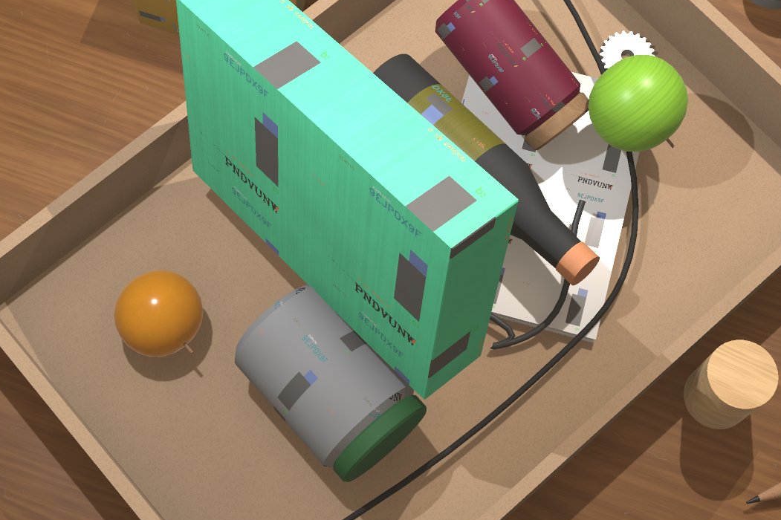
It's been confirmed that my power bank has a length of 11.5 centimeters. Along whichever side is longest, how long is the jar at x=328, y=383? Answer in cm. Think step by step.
Distance from the camera ≈ 95.3 cm
Edge pixels: (258, 317), (391, 450)
Apparent size = √((391 − 258)² + (450 − 317)²) = 188 px
Focal length ≈ 1300 px
Real size = distance from the camera × apparent size / focal length = 95.3 × 188 / 1300 = 13.8 cm
